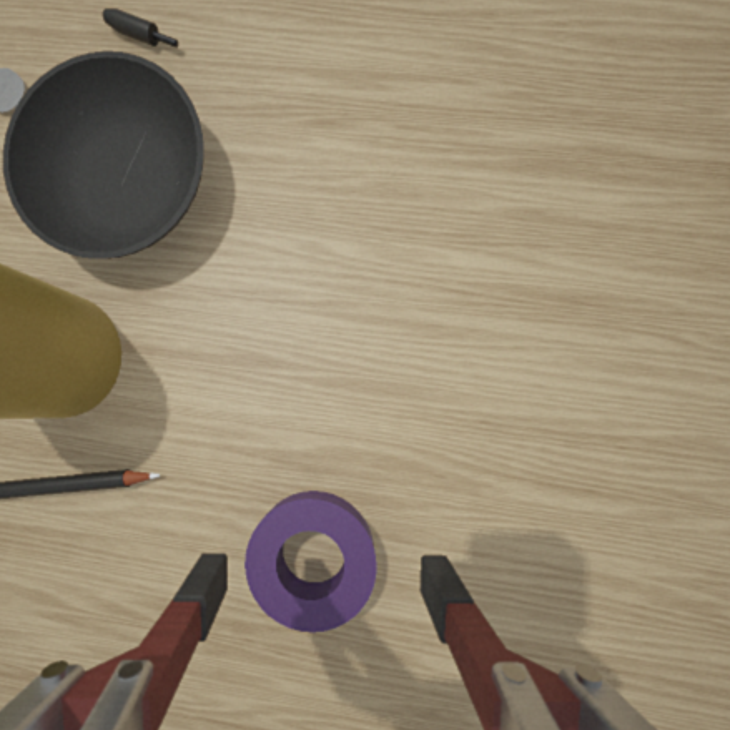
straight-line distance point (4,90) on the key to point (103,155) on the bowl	69mm
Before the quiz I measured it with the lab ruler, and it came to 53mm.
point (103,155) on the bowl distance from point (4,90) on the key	53mm
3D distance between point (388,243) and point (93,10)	158mm
